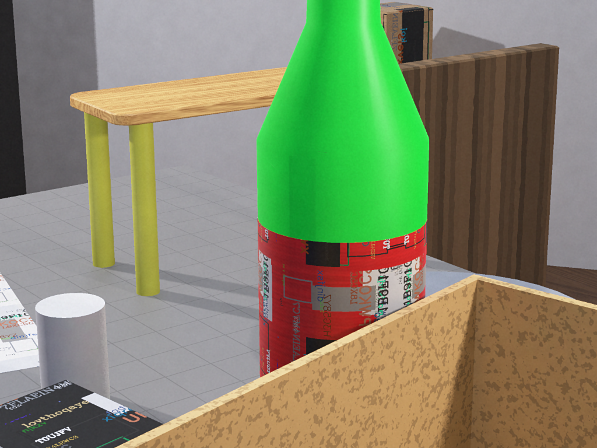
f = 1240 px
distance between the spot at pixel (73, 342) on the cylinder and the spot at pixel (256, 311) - 196 millimetres
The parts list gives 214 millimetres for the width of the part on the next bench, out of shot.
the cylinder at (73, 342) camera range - 687 millimetres
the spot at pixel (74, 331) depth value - 685 millimetres
